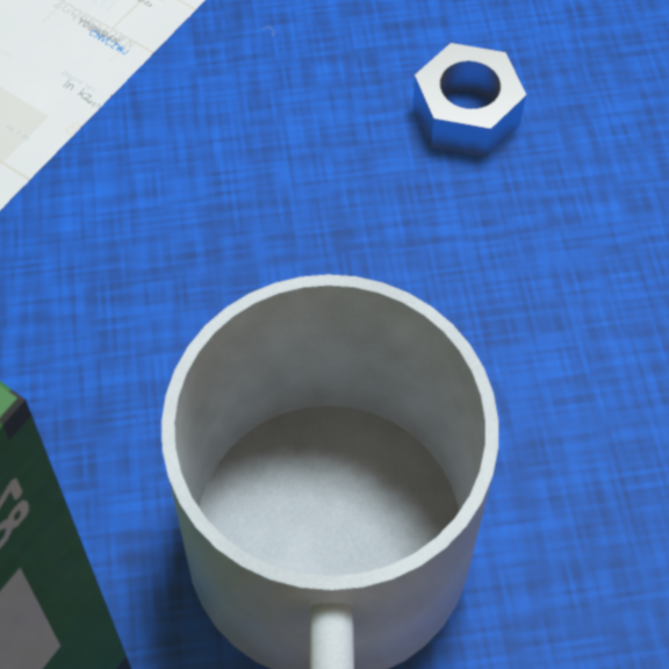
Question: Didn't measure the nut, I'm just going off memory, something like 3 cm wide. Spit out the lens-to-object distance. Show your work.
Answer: True span ~ 3.6 cm
Endpoints: (413, 90), (522, 109)
Span in pixels = sqrt((522 - 413)**2 + (109 - 90)**2) = 111 px
Focal length ~ 1420 px
Depth = focal length * true span / span in pixels = 1420 * 3.6 / 111 = 46.1 cm
